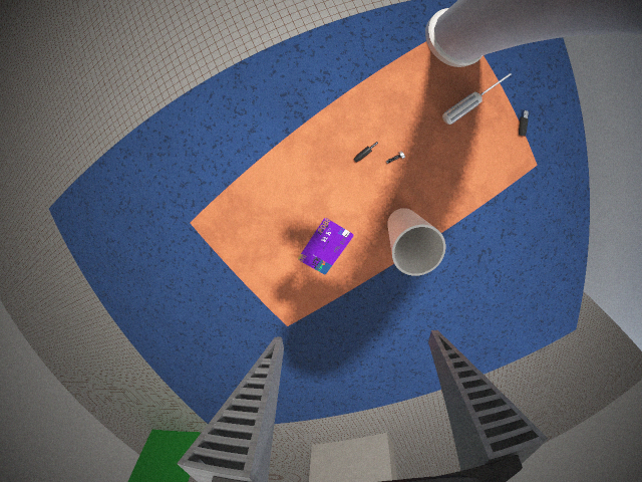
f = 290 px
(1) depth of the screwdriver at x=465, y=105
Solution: 0.338 m.
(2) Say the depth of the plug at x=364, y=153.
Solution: 0.384 m.
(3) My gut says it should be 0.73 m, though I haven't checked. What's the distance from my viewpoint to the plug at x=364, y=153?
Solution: 0.384 m.
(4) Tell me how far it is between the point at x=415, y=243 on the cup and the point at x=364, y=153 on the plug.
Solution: 0.151 m.
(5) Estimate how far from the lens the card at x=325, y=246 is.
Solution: 0.455 m.
